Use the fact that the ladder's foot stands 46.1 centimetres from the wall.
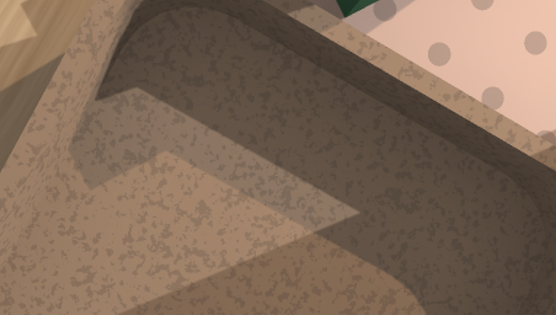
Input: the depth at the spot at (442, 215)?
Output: 21.8 centimetres
